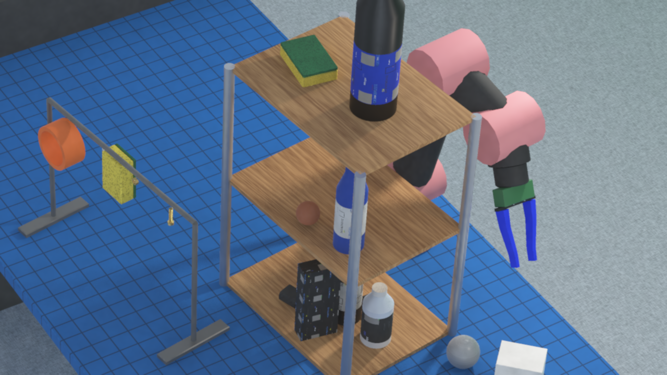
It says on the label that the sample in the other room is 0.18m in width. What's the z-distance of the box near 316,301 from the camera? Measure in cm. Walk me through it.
True size ≈ 8.7 cm
Endpoints: (296, 299), (339, 301)
Size in pixels = sqrt((339 - 296)^2 + (301 - 299)^2) = 43 px
Focal length ≈ 2330 px
Depth = focal length * true size / size in pixels = 2330 * 8.7 / 43 = 471.4 cm
